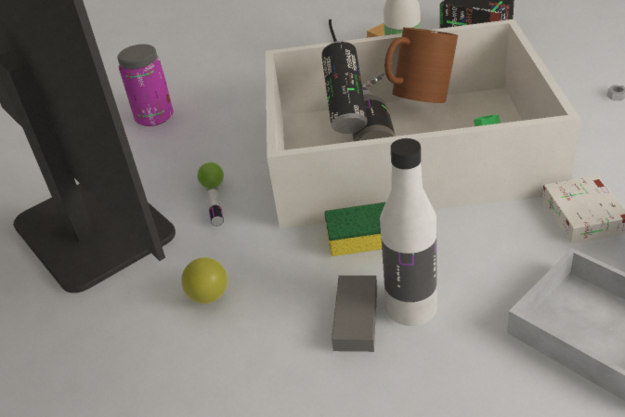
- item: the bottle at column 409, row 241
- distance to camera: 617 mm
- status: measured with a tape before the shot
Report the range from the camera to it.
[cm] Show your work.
Depth ~ 61.7 cm (your figure)
There's nothing to calculate: the depth is 61.7 cm.
